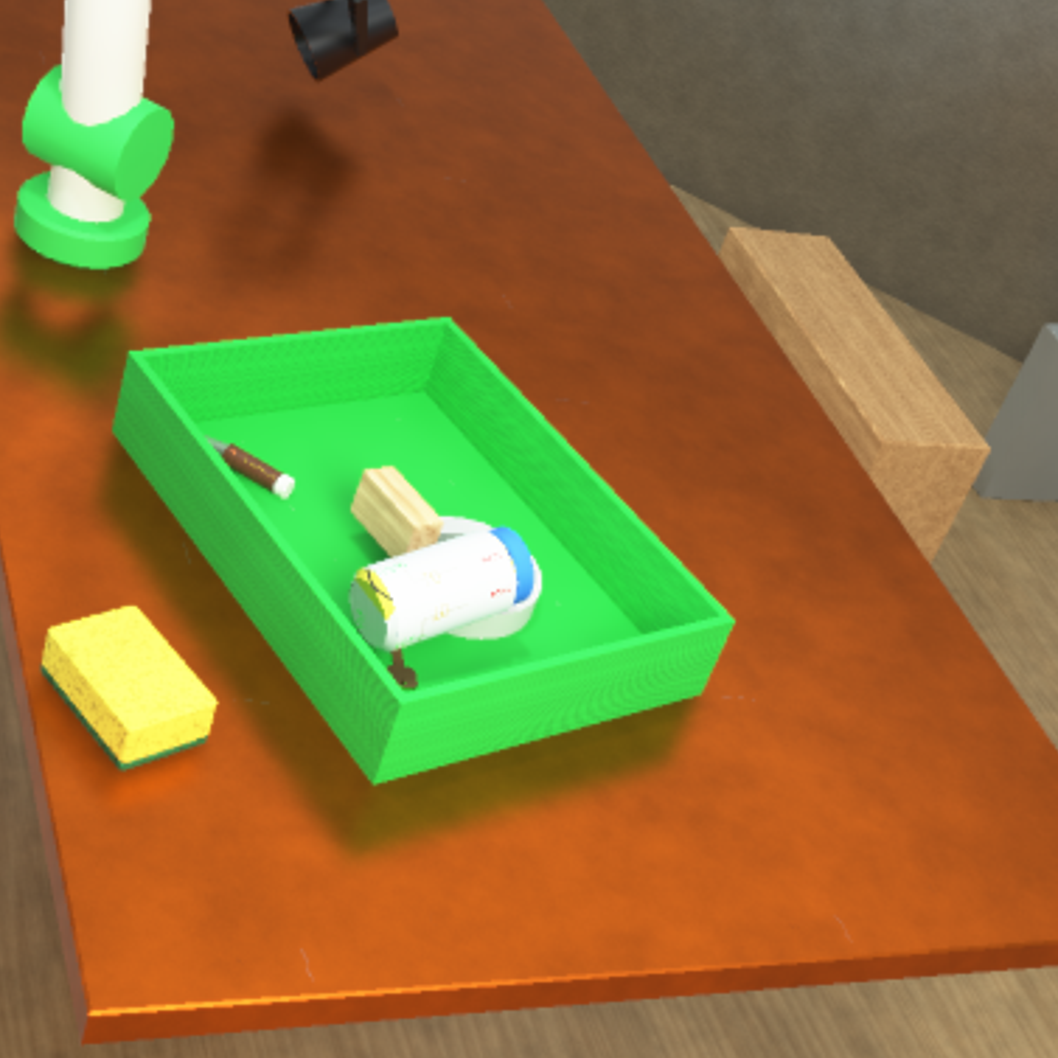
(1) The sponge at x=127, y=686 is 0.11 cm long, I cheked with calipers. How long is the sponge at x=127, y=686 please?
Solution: It looks closer to 0.11 m, so I'd double-check that 0.11 cm.
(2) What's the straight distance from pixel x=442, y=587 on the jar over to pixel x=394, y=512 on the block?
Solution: 0.1 m
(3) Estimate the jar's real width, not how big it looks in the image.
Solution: 0.06 m
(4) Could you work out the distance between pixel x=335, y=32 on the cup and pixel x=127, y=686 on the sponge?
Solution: 0.98 m
